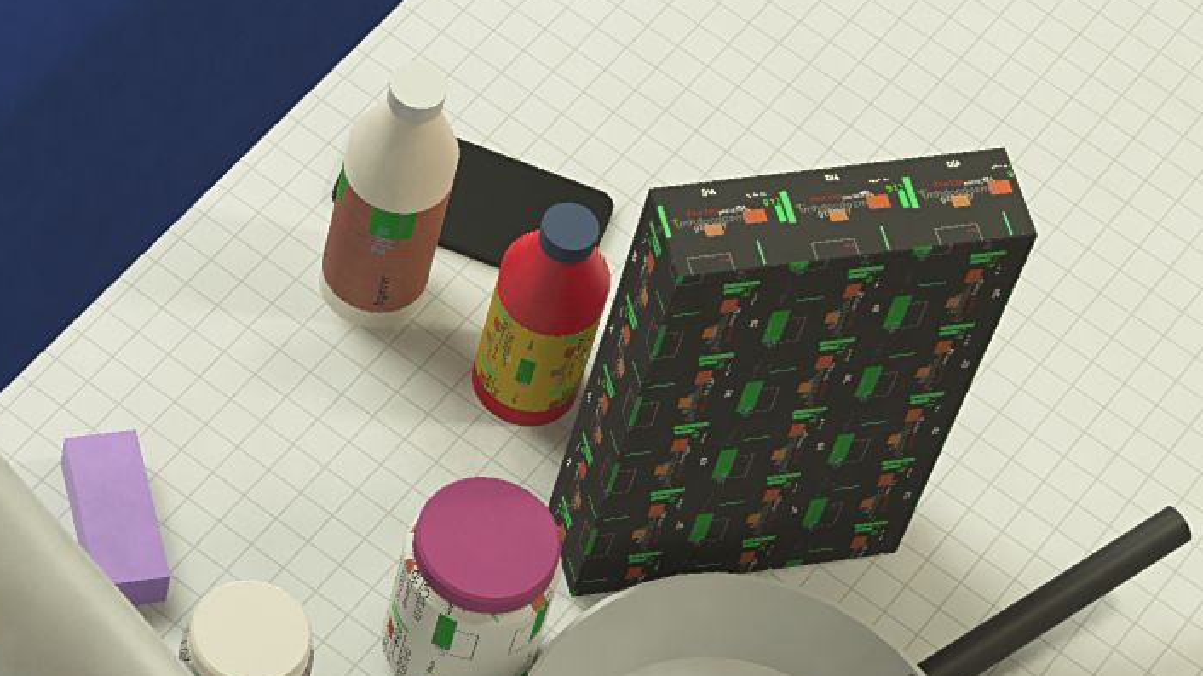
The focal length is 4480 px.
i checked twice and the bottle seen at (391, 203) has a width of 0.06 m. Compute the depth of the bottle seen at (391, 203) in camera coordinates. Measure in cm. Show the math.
Real span: about 6.0 cm, as given
Edge pixels: (339, 181), (445, 207)
Apparent span = sqrt((445 - 339)^2 + (207 - 181)^2) = 109 px
Depth = focal length * real span / apparent span = 4480 * 6.0 / 109 = 246.6 cm
